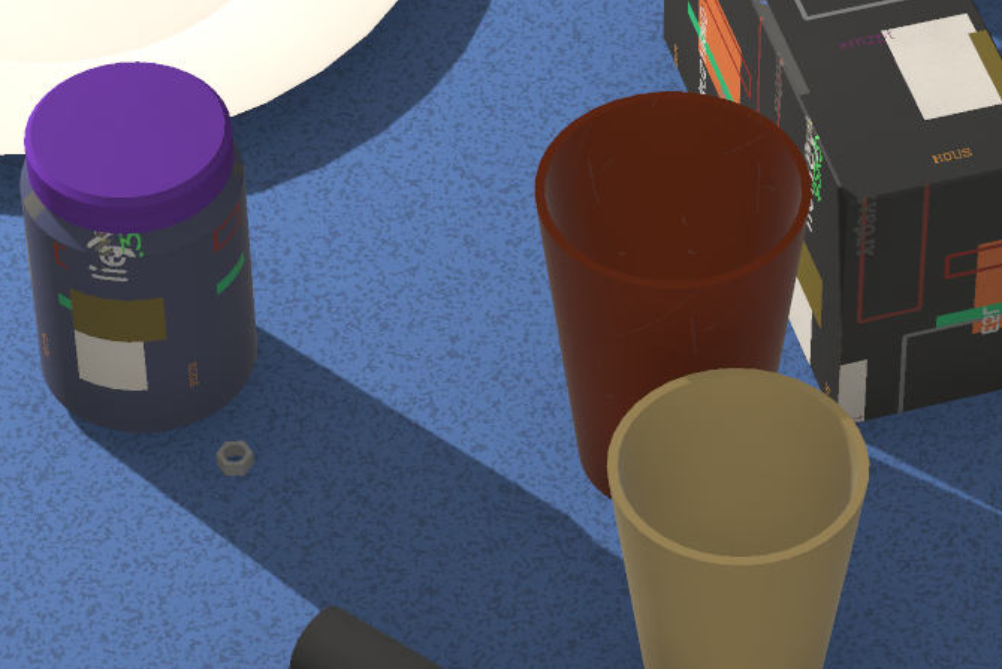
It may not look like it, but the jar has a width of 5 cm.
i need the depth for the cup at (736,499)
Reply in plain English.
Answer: The depth of the cup at (736,499) is 111 cm.
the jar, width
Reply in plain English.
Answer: The jar measures 5 cm across.
